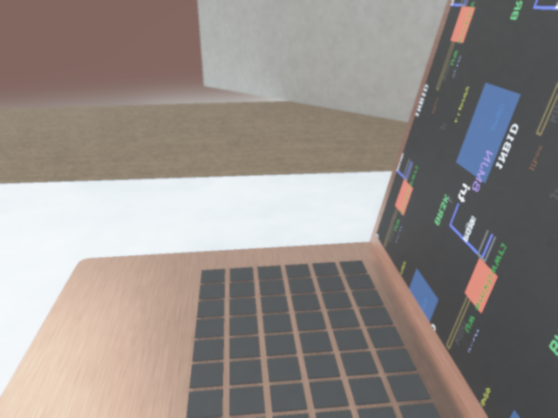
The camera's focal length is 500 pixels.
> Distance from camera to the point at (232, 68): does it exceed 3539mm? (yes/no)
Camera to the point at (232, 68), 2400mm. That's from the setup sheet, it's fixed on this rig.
no
